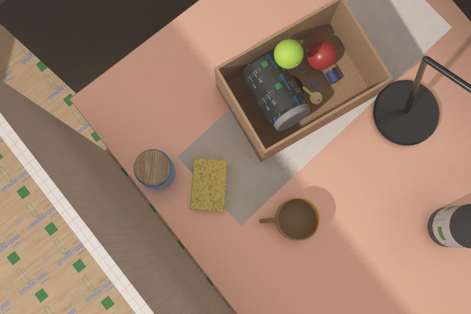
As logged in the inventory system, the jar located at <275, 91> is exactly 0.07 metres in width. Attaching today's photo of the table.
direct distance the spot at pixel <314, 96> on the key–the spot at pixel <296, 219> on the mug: 0.22 metres
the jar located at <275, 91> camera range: 1.12 metres
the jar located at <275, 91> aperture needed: 0.07 metres
